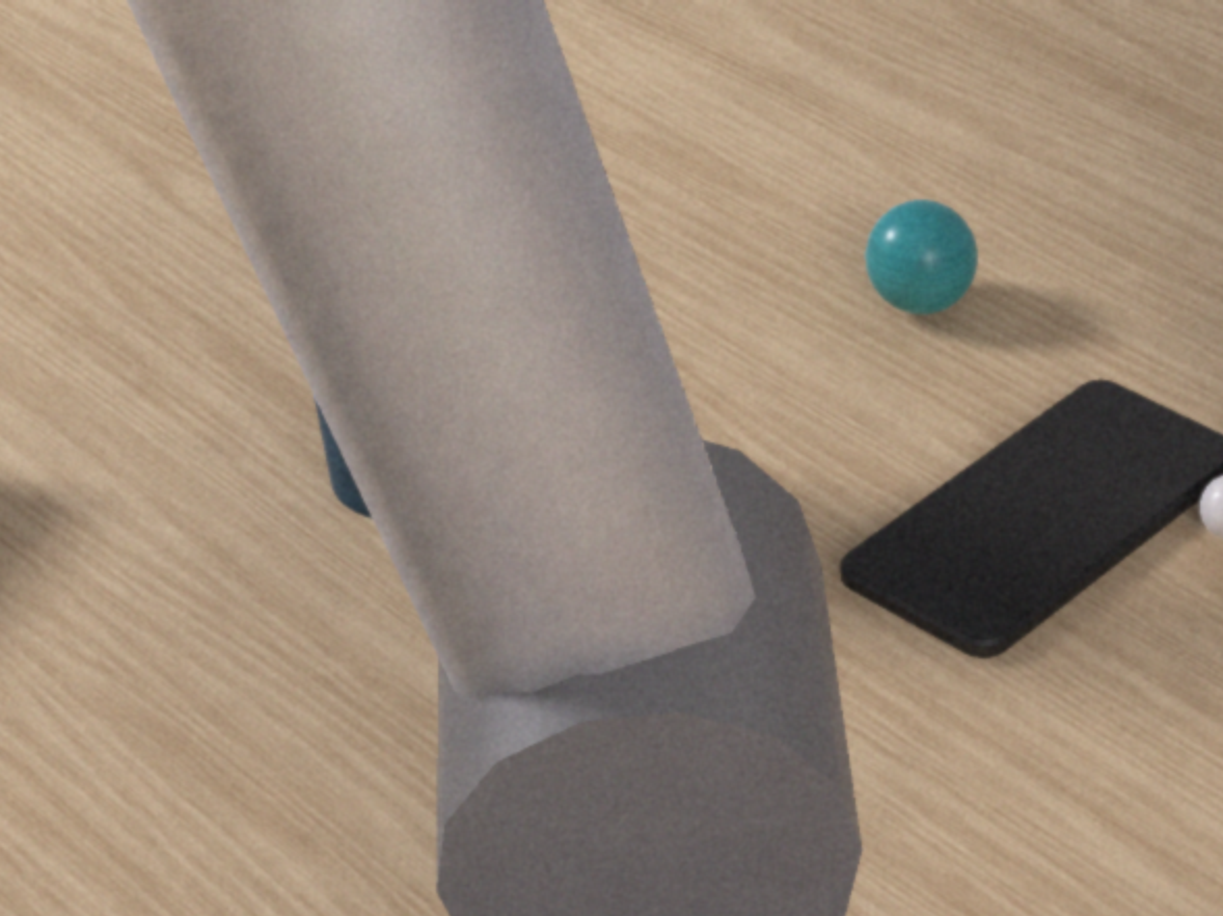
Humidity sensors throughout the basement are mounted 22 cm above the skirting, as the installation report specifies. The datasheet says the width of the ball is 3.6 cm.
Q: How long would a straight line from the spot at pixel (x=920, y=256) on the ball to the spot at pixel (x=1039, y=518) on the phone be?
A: approximately 11.7 cm
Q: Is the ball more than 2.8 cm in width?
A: yep
